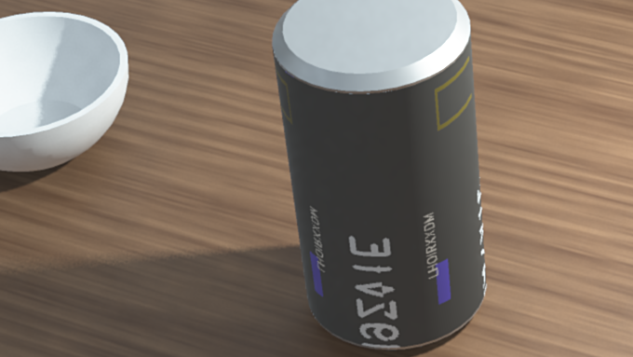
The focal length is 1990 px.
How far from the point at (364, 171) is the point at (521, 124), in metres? approx 0.167 metres
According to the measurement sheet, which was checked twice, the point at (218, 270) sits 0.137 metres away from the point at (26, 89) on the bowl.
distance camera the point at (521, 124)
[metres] That's 0.76 metres.
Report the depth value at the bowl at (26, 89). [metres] The camera is 0.798 metres from the bowl at (26, 89).
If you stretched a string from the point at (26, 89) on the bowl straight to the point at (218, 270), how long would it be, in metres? I'll go with the given 0.137 metres.
